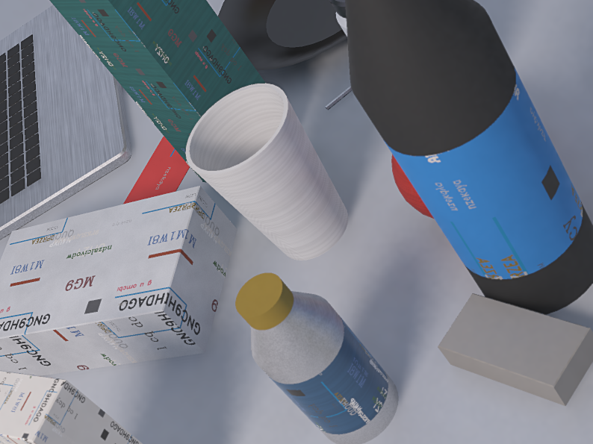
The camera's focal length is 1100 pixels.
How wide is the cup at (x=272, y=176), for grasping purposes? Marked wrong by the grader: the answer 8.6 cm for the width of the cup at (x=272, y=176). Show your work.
Depth: about 73.9 cm
Edges: (227, 199), (316, 152)
Apparent span = sqrt((316 - 227)^2 + (199 - 152)^2) = 101 px
Physical span = depth * apparent span / focal length = 73.9 * 101 / 1100 = 6.8 cm
